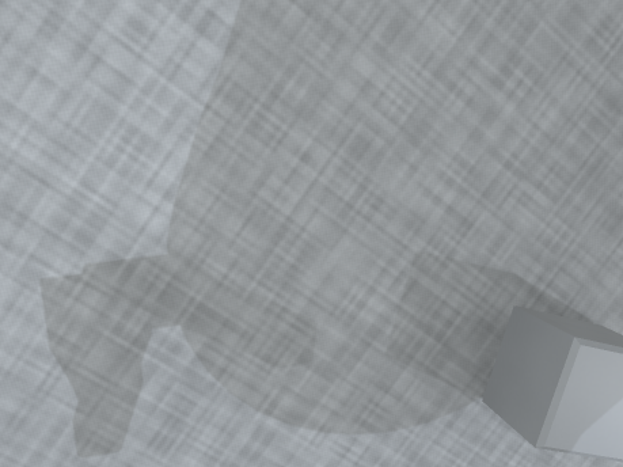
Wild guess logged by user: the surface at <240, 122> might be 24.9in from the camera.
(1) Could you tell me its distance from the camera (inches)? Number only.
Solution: 4.3
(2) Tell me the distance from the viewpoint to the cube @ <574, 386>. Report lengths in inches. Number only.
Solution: 4.3
